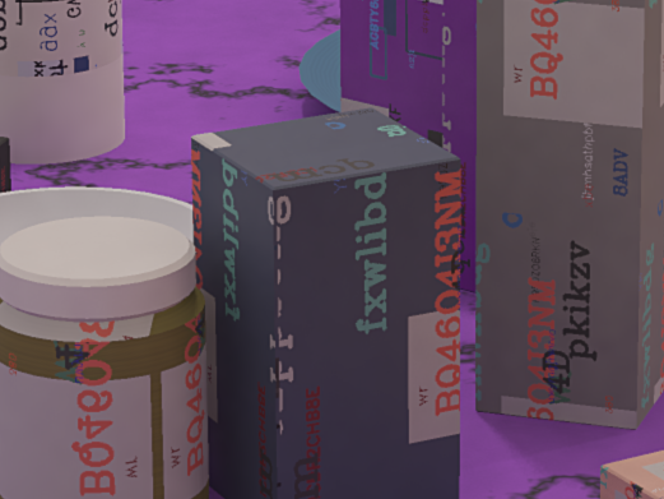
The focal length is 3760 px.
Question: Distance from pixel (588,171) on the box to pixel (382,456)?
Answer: 0.13 metres

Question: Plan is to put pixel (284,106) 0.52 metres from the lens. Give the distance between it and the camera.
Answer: 1.73 metres

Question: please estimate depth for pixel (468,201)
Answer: 1.48 metres

